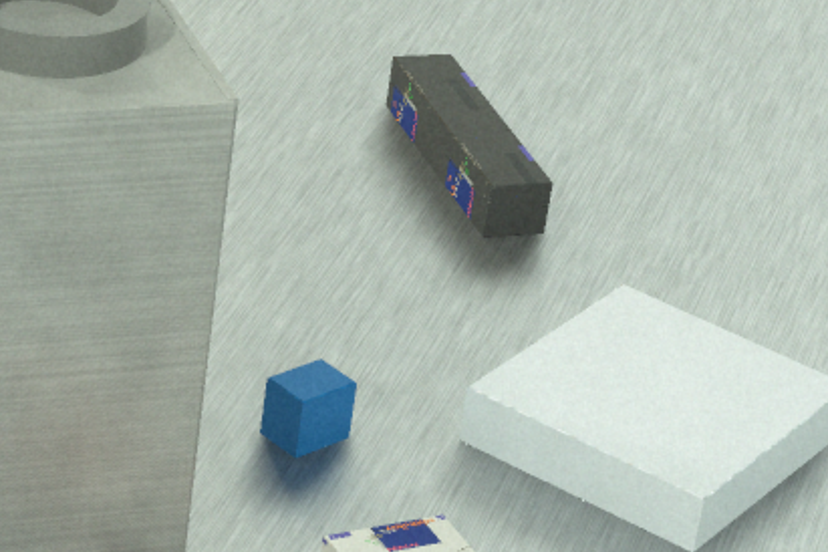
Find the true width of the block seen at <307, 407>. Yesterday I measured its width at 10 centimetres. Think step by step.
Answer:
Real size = 10.0 cm (your figure)
There's nothing to calculate: the width is 10.0 cm.
